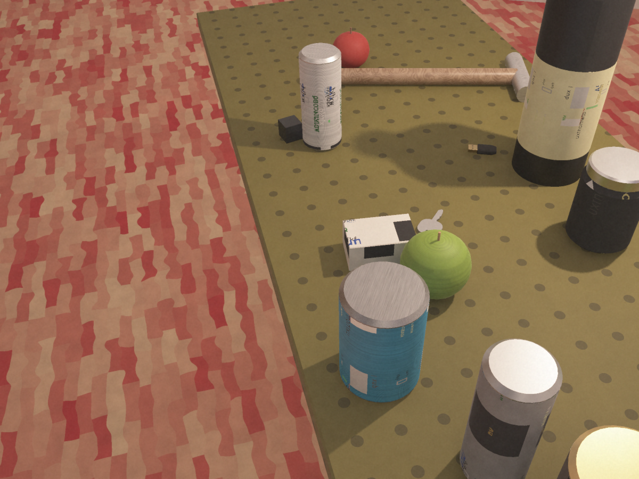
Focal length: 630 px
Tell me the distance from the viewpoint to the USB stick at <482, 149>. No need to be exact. About 84 cm.
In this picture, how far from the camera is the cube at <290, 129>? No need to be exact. About 86 cm.
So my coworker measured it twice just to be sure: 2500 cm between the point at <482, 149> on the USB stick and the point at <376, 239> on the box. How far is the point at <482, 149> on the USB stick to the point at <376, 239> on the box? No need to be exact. 2500 cm can't be right. It looks like about 26 cm.
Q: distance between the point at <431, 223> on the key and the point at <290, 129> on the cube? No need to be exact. About 25 cm.
